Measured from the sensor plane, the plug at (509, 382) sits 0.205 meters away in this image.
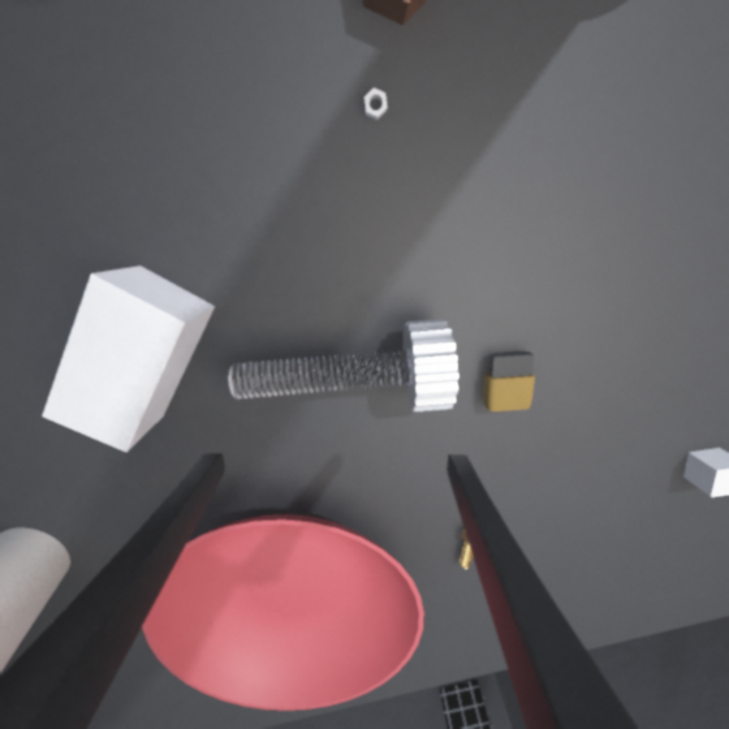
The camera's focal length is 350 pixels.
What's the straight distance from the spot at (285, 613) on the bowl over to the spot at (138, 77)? about 0.353 meters
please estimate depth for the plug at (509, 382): 0.205 meters
